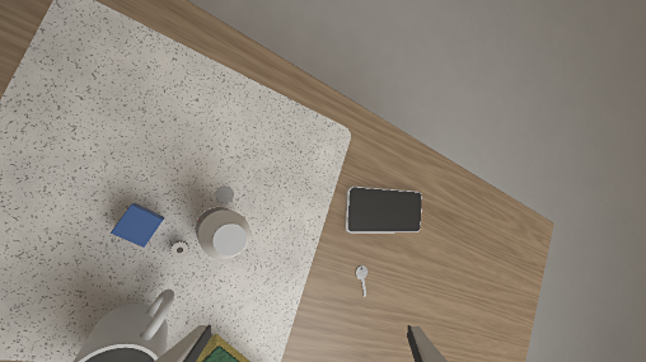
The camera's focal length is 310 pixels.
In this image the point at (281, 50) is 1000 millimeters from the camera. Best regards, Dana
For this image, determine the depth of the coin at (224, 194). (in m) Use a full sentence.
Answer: The distance from the camera to the coin at (224, 194) is 0.335 metres.
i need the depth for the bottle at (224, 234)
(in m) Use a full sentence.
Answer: The bottle at (224, 234) has a depth from the camera of 0.246 metres.
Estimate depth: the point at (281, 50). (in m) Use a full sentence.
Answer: The camera is separated from the point at (281, 50) by 1 metre.
